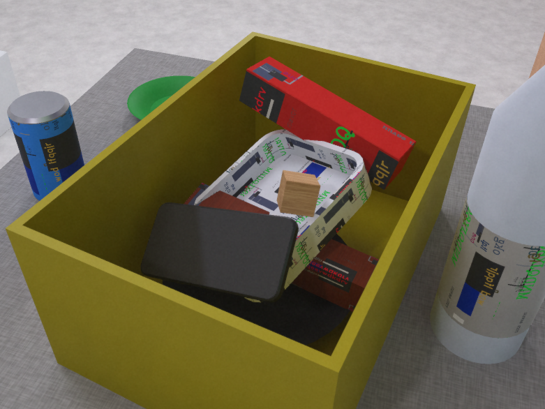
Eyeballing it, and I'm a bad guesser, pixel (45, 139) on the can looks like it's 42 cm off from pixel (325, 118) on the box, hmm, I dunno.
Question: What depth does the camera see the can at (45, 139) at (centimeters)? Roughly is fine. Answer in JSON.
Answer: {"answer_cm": 63}

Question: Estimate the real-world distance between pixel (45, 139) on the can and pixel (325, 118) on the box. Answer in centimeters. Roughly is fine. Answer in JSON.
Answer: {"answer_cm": 31}

